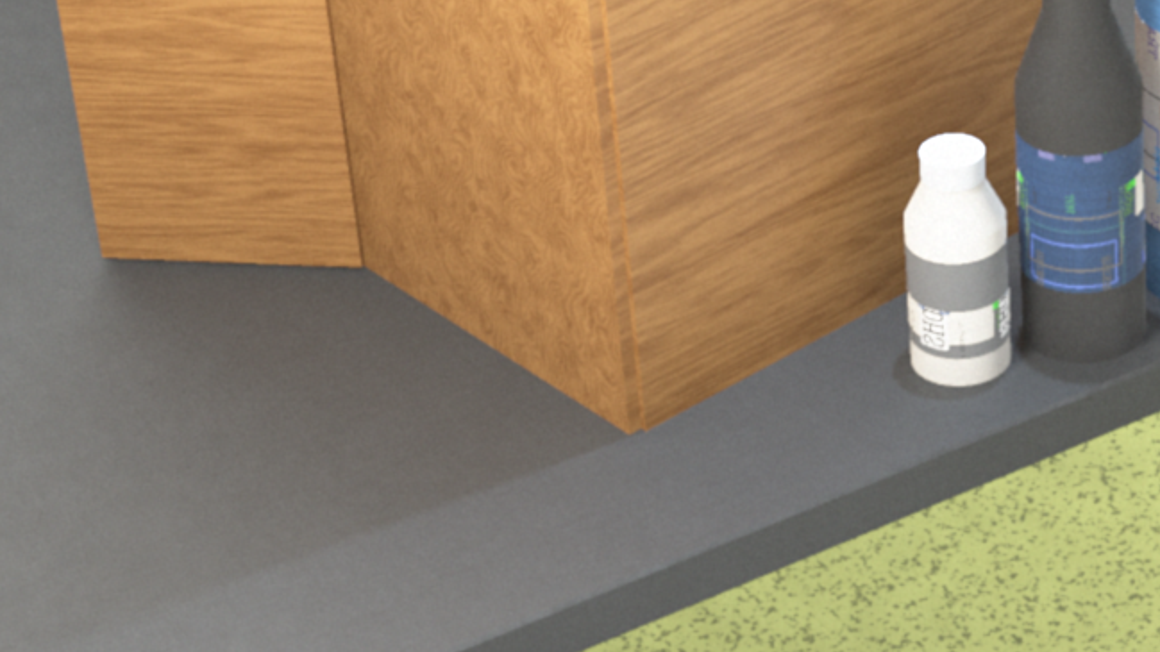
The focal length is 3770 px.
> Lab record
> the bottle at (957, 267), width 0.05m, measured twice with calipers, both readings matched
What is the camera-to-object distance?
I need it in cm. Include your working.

True size: about 5.0 cm (as stated)
Edge pixels: (907, 262), (1007, 257)
Size in pixels = sqrt((1007 - 907)^2 + (262 - 257)^2) = 100 px
Distance from the camera = focal length * true size / size in pixels = 3770 * 5.0 / 100 = 188.5 cm
